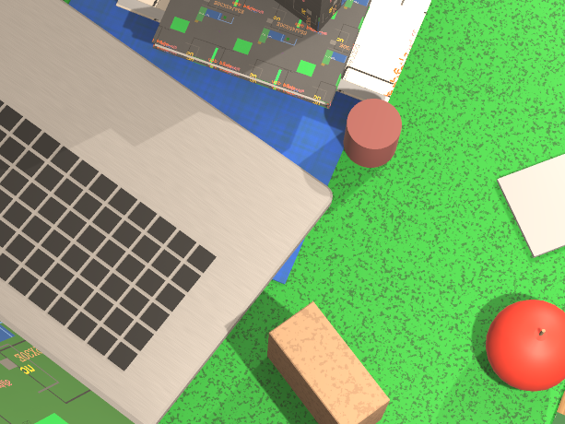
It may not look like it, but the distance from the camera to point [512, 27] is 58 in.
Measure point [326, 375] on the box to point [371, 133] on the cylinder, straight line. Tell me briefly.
10.2 in
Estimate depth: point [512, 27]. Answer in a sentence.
It's 58 in, as stated.
